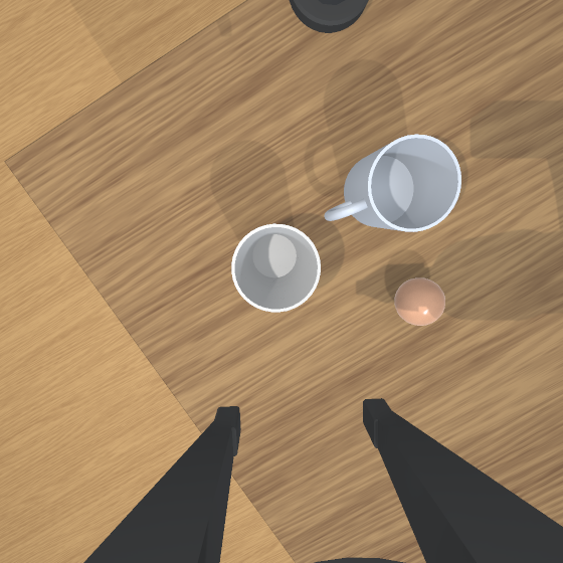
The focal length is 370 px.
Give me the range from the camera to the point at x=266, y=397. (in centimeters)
about 48.6 cm
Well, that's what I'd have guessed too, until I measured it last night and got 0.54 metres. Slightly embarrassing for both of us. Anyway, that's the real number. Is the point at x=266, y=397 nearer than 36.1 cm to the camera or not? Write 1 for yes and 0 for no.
0
